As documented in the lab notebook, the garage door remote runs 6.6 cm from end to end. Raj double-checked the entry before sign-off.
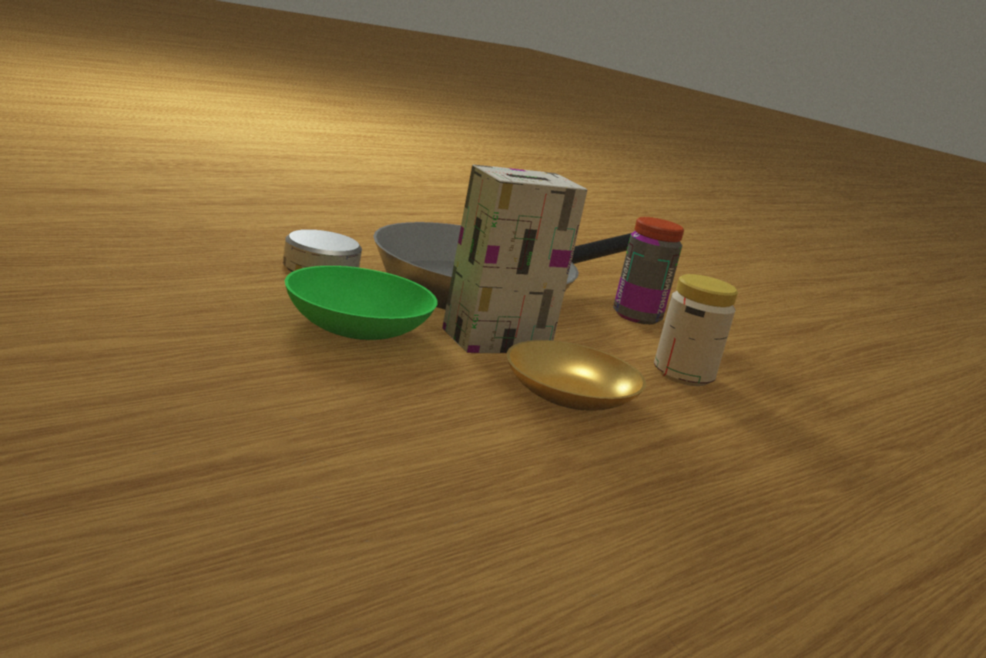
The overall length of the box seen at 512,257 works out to 17.8 cm.
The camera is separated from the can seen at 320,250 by 102.4 cm.
